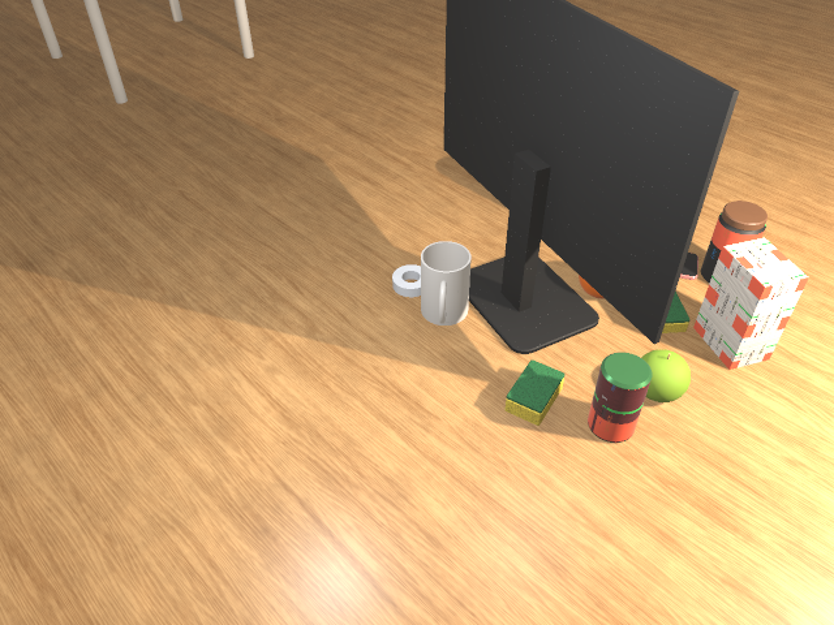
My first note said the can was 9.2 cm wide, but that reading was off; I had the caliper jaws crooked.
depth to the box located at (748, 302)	101.4 cm.
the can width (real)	6.3 cm.
